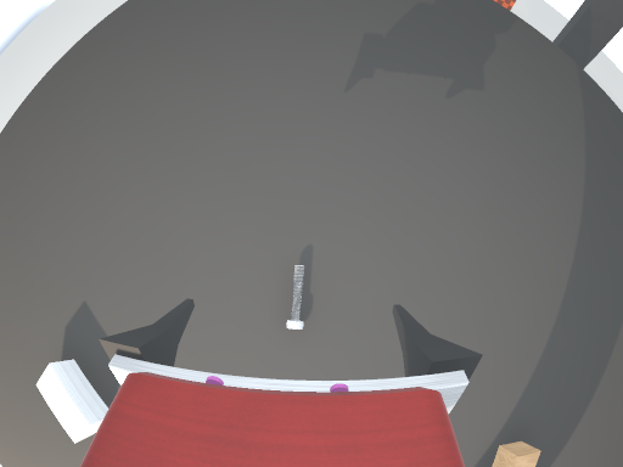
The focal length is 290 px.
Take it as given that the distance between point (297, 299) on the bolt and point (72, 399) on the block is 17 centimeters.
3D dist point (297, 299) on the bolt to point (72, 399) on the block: 17 centimeters
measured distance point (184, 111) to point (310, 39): 13.5 centimeters
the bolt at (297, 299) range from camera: 16.2 centimeters
